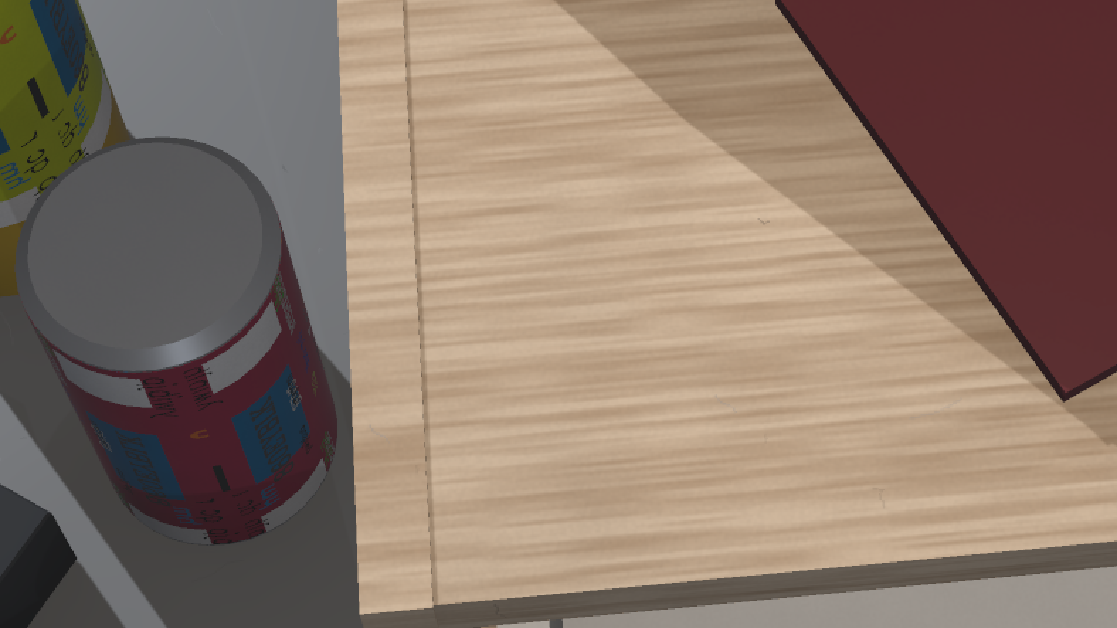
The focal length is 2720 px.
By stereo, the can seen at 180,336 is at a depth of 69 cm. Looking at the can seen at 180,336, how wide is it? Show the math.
Distance ≈ 69.0 cm (given)
Edge pixels: (69, 398), (297, 284)
Apparent span = √((297 - 69)² + (398 - 284)²) = 255 px
Physical span = distance × apparent span / focal length = 69.0 × 255 / 2720 = 6.5 cm
